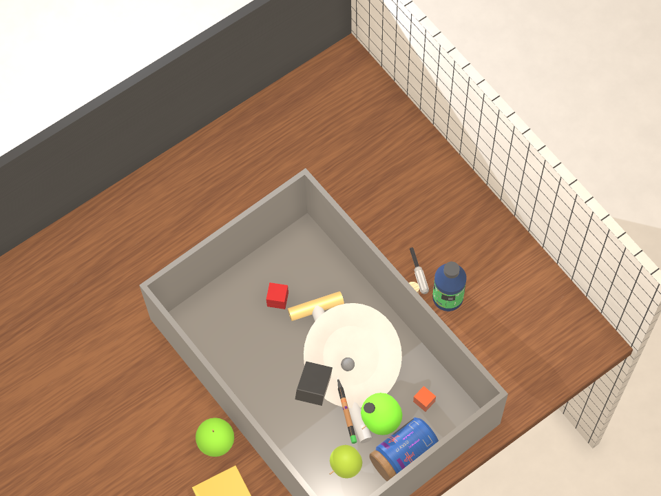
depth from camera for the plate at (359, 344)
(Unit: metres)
2.9 m.
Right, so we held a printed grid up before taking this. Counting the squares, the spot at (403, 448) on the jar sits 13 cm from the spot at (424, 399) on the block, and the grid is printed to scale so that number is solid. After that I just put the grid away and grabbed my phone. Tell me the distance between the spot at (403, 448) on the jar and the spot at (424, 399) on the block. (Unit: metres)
0.13 m.
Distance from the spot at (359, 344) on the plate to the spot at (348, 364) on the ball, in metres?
0.06 m.
